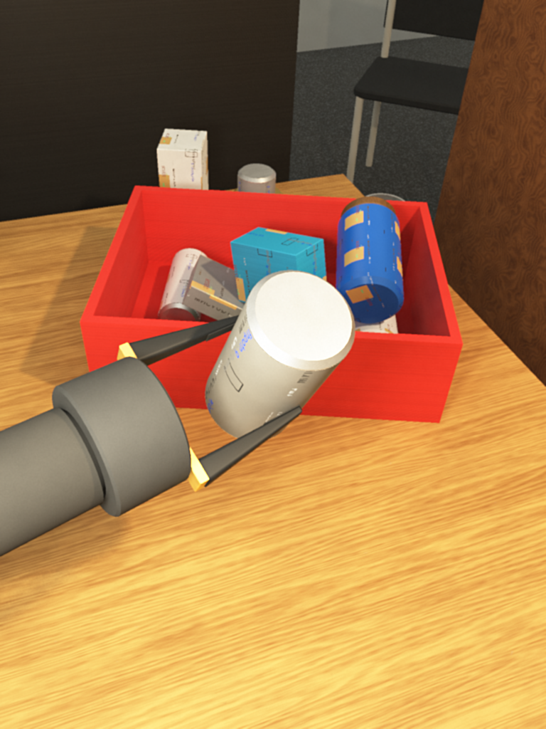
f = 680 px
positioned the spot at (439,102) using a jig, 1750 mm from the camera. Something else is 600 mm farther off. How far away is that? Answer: 2350 mm
